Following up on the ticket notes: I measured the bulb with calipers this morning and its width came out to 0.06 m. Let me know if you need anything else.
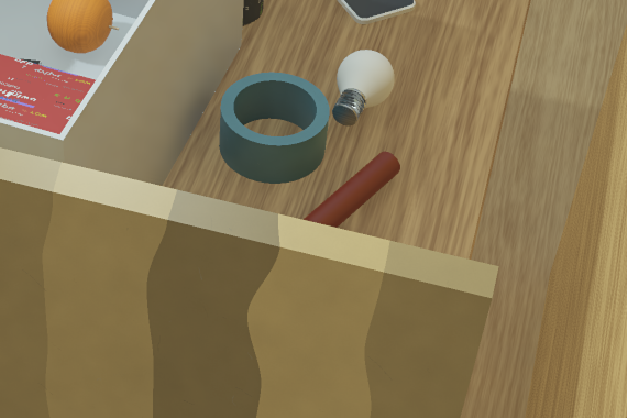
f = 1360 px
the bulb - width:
0.06 m
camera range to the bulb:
1.52 m
